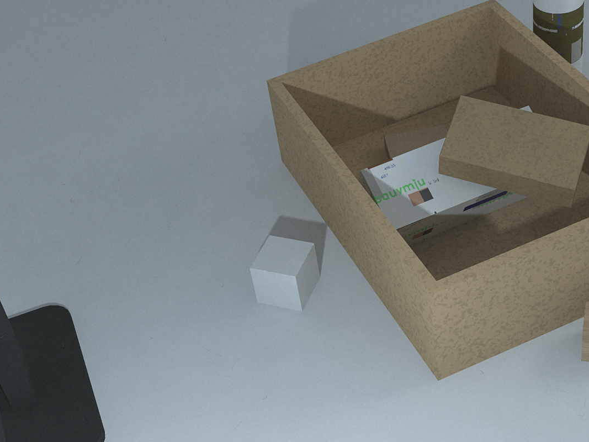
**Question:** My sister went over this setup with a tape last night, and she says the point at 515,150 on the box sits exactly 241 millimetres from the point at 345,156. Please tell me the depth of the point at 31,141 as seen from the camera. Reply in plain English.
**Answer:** It's 1352 millimetres away.

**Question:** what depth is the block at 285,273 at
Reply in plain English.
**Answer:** 1061 millimetres.

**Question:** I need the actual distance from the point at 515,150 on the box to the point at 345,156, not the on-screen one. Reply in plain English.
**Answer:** I get 241 millimetres.

